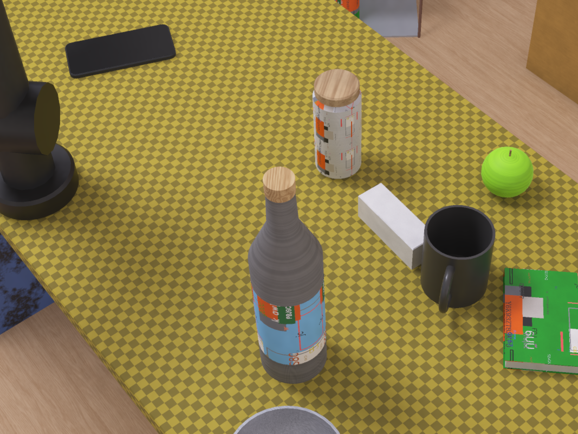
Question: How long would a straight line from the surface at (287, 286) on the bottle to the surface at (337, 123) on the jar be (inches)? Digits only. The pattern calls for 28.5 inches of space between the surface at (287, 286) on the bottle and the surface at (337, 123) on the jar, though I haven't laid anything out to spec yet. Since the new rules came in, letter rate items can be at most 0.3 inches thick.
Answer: 12.4

